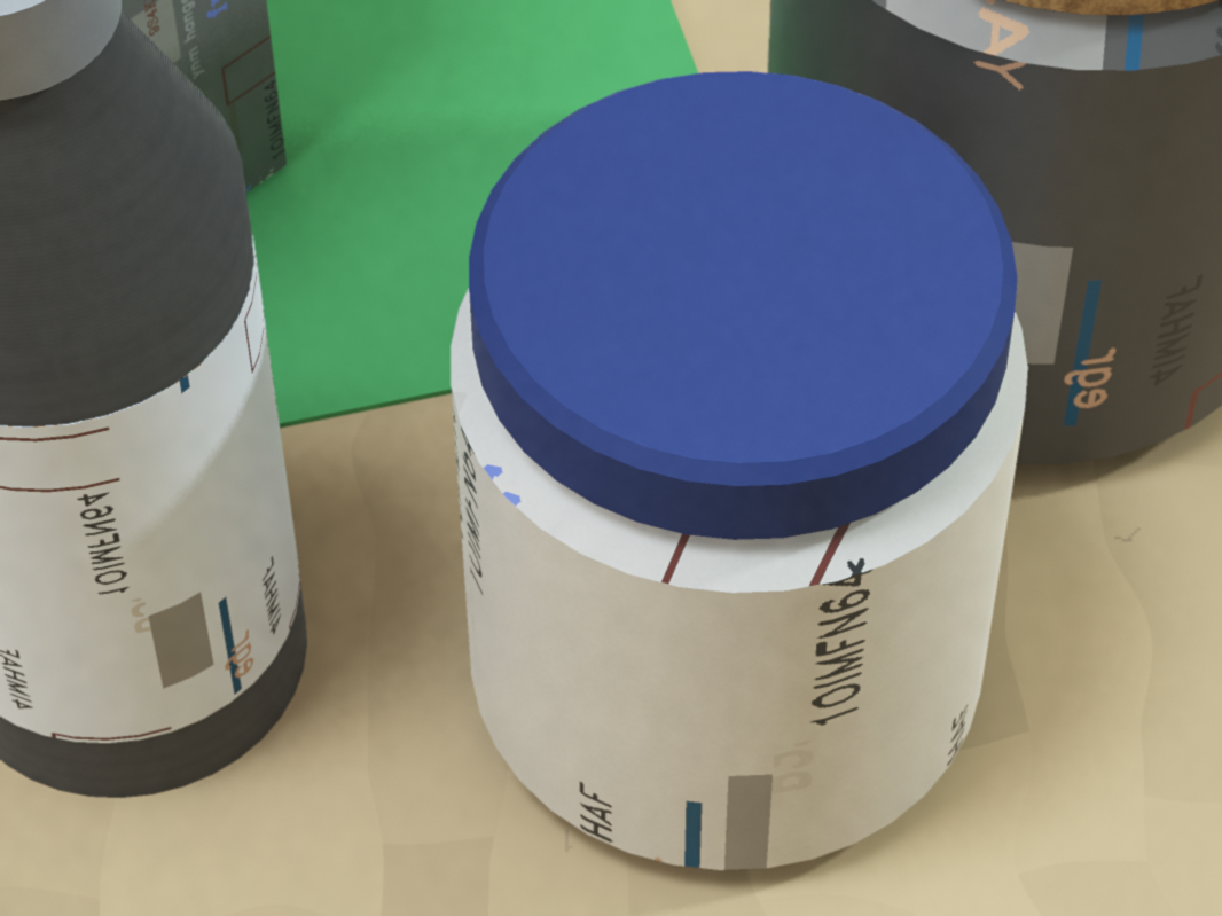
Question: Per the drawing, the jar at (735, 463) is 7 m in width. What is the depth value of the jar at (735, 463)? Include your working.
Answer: 7 m can't be right, so I'll go by the picture.
Actual size: about 7.3 cm
Opposite edges: (459, 481), (1015, 458)
Size in pixels = sqrt((1015 - 459)^2 + (481 - 458)^2) = 556 px
Focal length: about 3210 px
Depth = focal length * actual size / size in pixels = 3210 * 7.3 / 556 = 42.1 cm
